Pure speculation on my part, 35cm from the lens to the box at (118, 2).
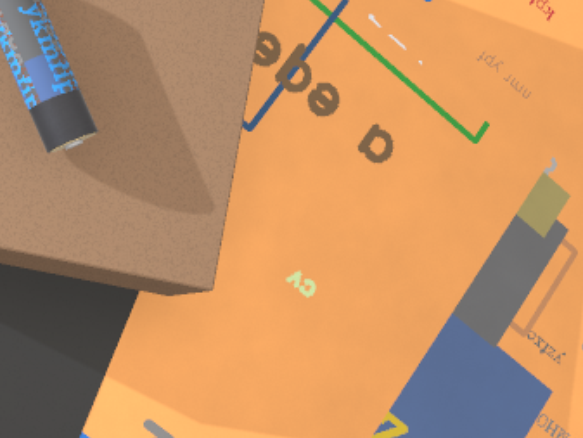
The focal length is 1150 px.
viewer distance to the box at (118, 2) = 46cm
